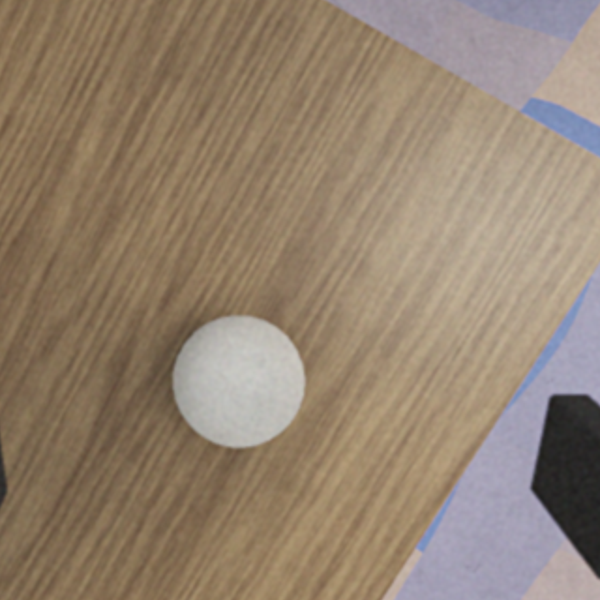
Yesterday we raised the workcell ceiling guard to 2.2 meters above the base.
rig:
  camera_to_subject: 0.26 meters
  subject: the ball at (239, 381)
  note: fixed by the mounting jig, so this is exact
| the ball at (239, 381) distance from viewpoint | 0.26 meters. |
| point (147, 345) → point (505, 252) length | 0.173 meters. |
